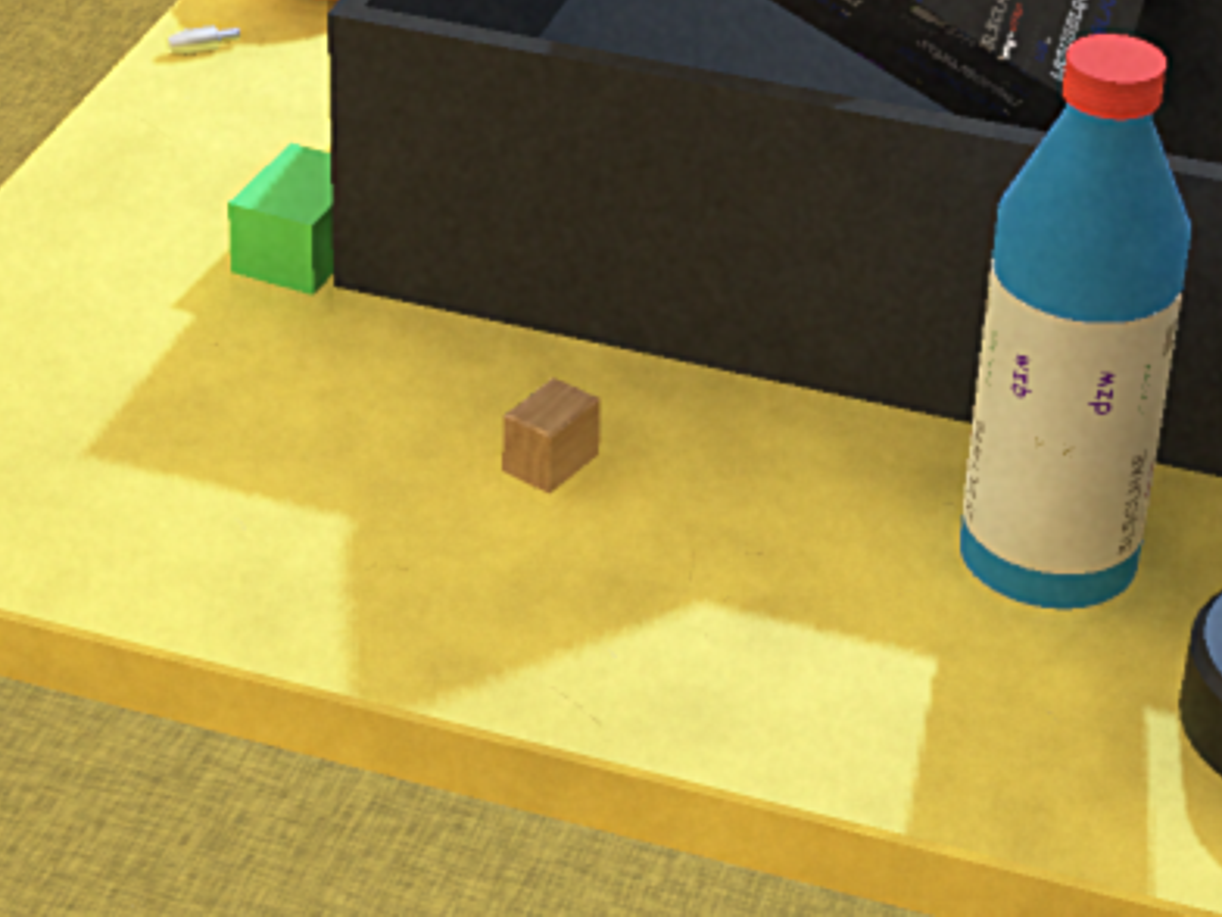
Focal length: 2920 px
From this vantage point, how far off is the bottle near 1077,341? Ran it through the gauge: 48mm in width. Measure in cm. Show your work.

Physical size ≈ 4.8 cm (your figure)
Edges: (987, 308), (1173, 334)
Apparent size = √((1173 − 987)² + (334 − 308)²) = 188 px
Distance = focal length × physical size / apparent size = 2920 × 4.8 / 188 = 74.6 cm
